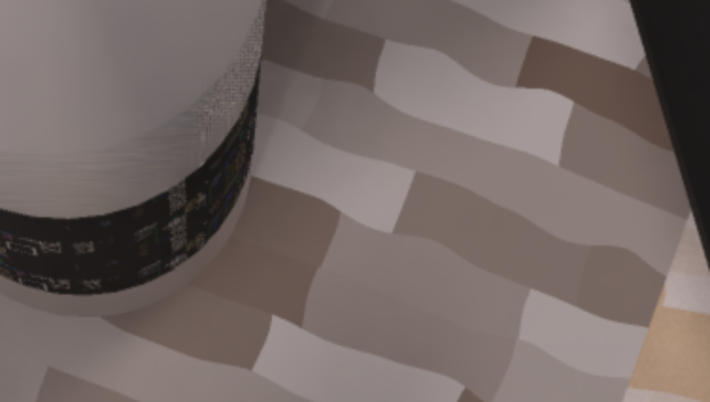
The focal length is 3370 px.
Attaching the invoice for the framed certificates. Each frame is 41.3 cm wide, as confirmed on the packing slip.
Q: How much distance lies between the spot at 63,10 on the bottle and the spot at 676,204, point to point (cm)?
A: 31
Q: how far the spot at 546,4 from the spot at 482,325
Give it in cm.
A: 8.9
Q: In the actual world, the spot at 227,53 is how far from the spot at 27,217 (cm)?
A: 9.6
